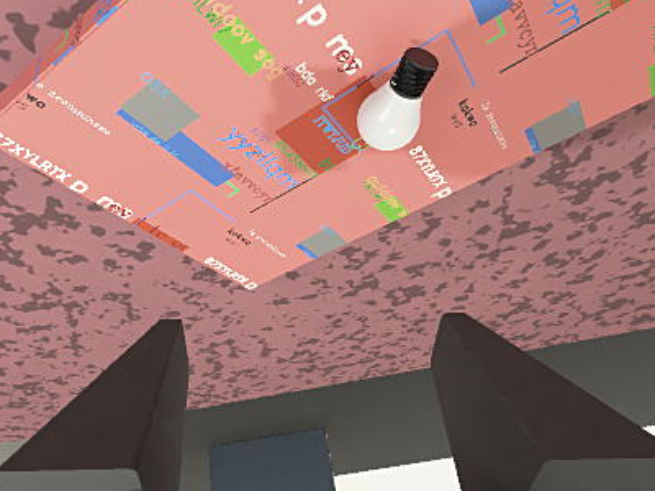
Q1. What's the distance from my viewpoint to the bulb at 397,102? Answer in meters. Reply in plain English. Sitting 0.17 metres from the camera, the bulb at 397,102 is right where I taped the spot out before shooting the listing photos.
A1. The camera is 0.17 metres from the bulb at 397,102.

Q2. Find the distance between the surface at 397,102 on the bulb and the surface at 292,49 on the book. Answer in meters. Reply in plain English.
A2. 0.039 metres

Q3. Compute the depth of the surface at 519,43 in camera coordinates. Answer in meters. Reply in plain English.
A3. That's 0.181 metres.

